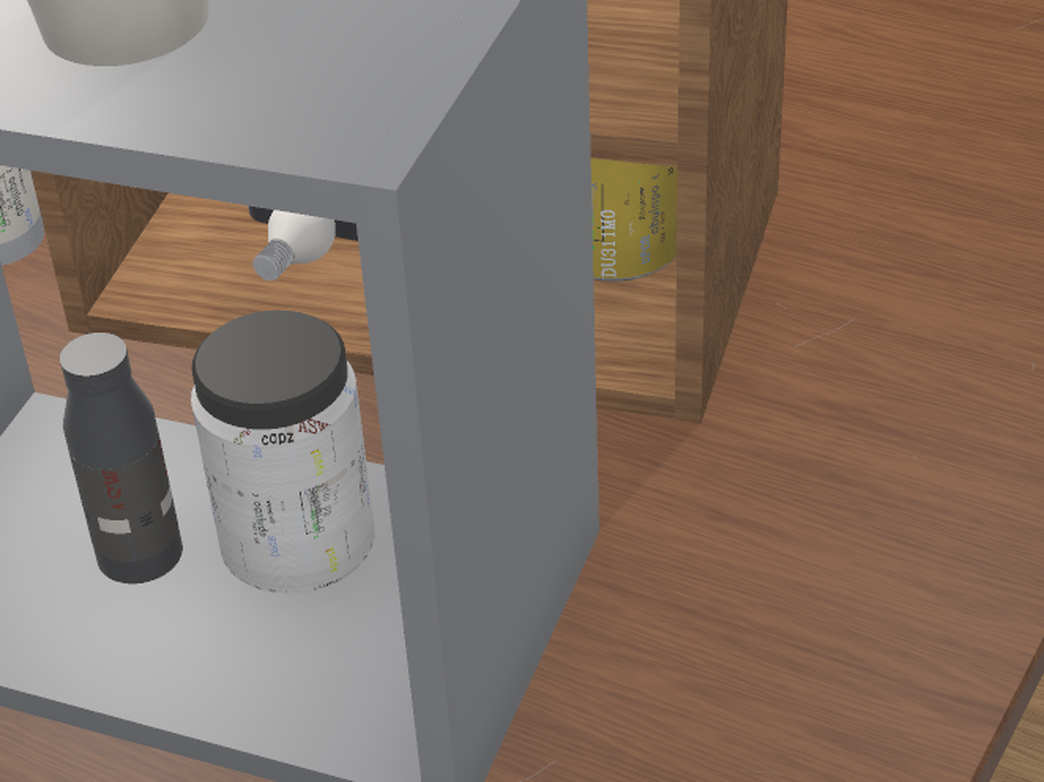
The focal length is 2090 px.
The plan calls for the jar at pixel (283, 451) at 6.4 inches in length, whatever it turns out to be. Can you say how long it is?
Somewhere around 5.1 inches.
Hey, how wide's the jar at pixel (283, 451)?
Close to 2.8 inches.
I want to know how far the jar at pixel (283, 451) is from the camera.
That's 35.7 inches.
